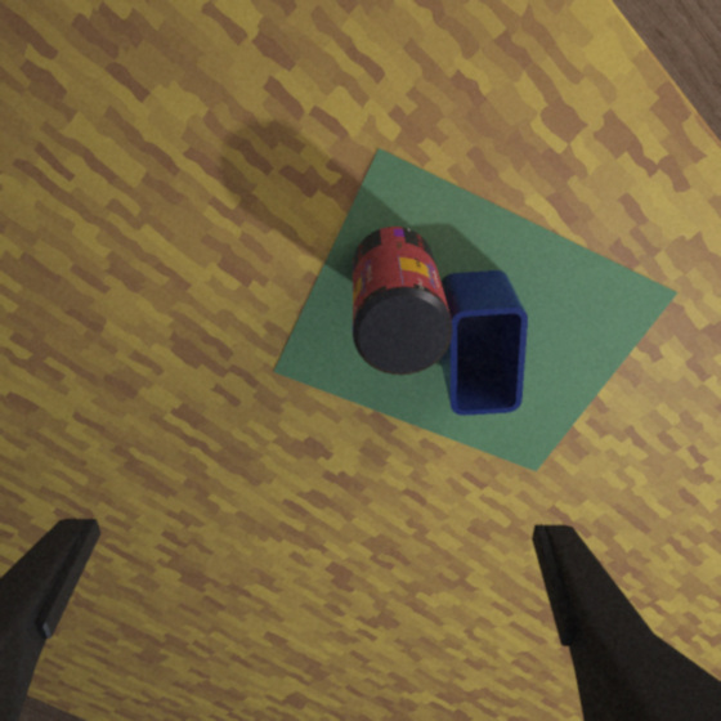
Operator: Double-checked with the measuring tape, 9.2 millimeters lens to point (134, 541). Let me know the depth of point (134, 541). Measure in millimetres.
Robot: 9.2 millimeters can't be right. It looks like about 689 millimeters.
